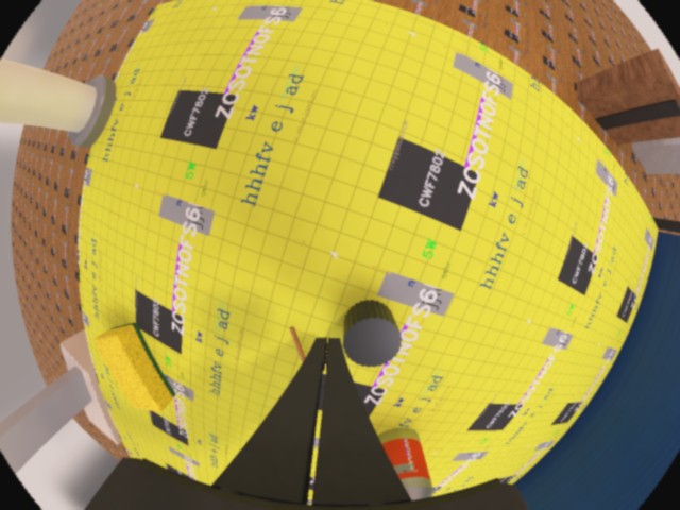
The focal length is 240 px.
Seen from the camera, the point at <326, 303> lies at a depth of 18 centimetres.
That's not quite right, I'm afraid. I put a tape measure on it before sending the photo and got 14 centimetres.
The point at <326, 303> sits 14 centimetres from the camera.
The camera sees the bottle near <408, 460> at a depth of 12.5 centimetres.
